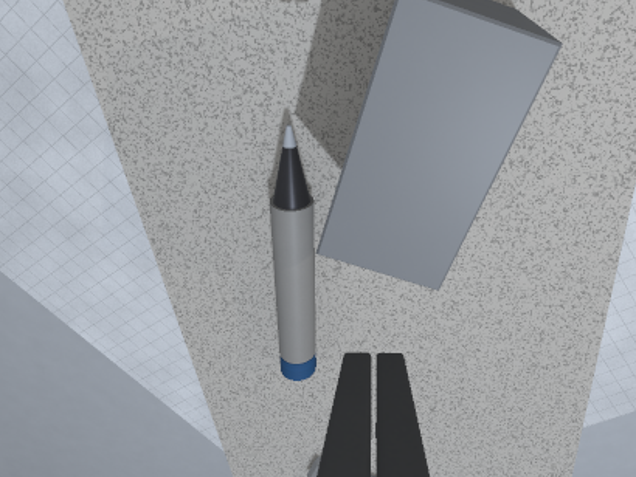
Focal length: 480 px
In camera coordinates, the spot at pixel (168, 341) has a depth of 27 cm.
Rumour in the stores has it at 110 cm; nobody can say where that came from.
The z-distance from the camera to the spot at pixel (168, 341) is 27 cm.
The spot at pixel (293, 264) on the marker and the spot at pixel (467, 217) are 9.1 cm apart.
